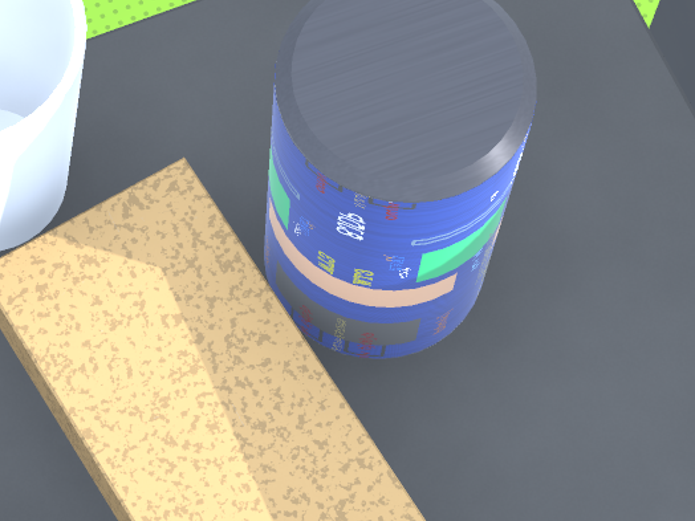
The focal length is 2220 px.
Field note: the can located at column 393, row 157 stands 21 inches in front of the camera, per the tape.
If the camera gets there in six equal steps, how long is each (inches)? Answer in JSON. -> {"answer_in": 3.5}
